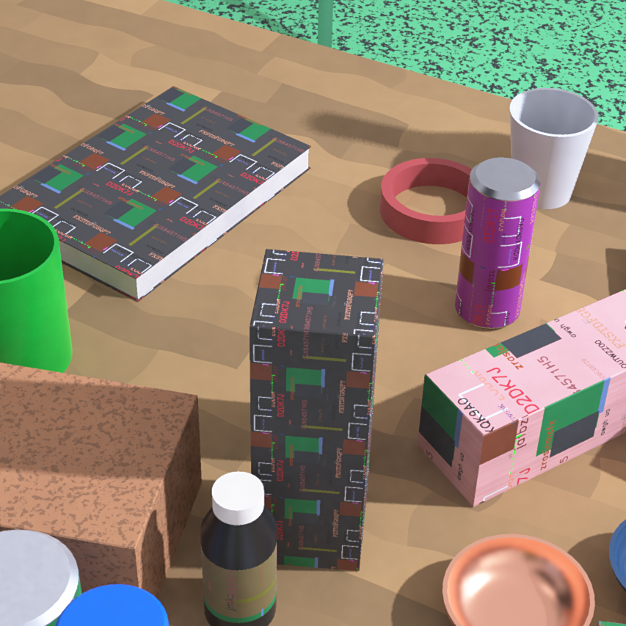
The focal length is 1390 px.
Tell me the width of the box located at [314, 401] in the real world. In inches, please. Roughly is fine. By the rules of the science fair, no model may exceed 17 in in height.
3

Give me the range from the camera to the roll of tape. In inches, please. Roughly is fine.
46

